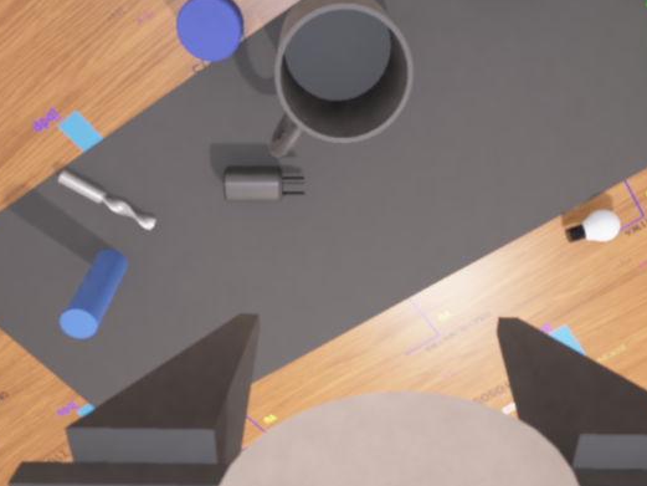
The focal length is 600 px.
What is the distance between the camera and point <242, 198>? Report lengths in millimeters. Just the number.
466
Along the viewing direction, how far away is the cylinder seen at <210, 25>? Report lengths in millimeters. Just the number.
404
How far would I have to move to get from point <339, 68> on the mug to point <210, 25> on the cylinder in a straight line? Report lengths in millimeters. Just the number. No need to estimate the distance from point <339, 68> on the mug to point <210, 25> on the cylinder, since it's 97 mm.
97
